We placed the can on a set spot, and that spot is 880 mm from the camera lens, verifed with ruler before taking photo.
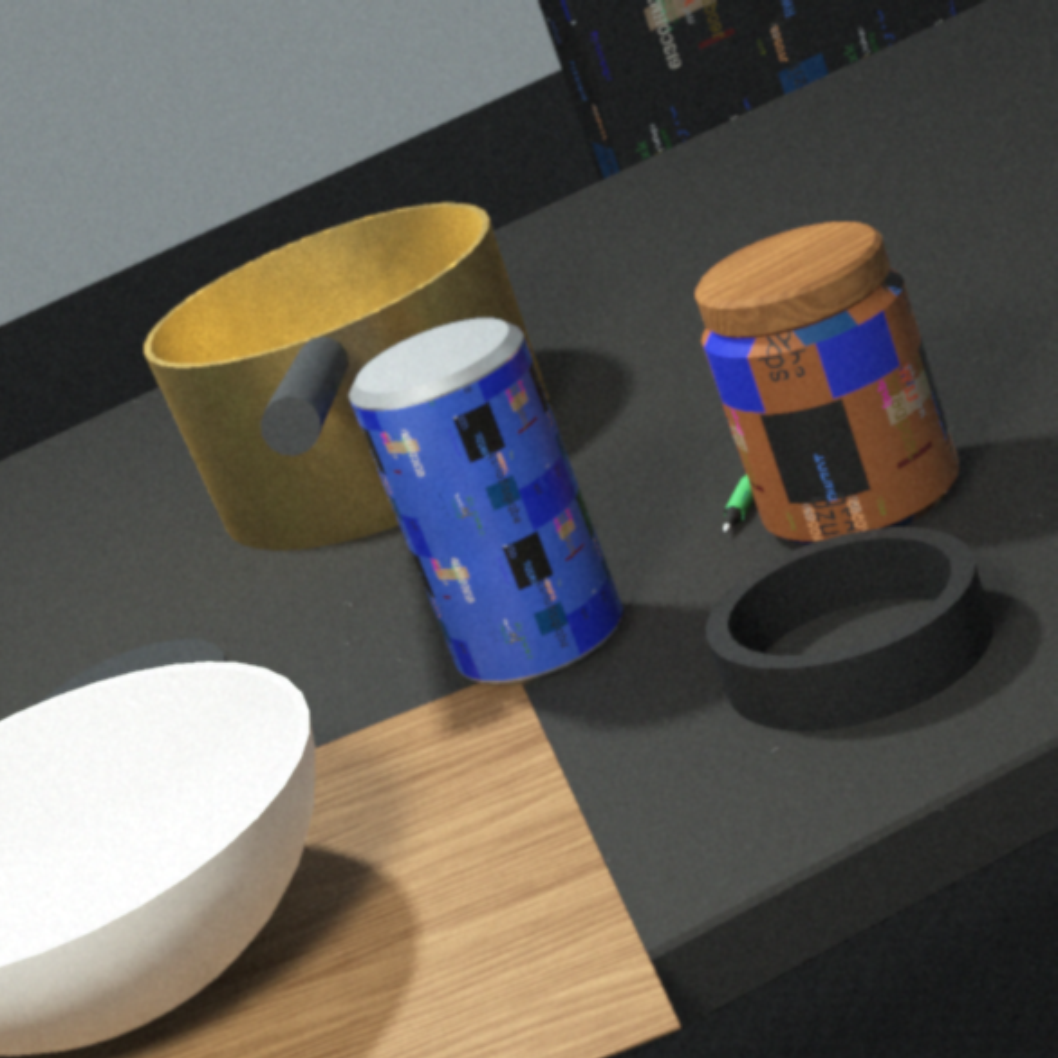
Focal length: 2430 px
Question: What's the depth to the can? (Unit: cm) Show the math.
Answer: Distance from the camera ≈ 88.0 cm (your figure)
No estimate is needed, so the answer is 88.0 cm.
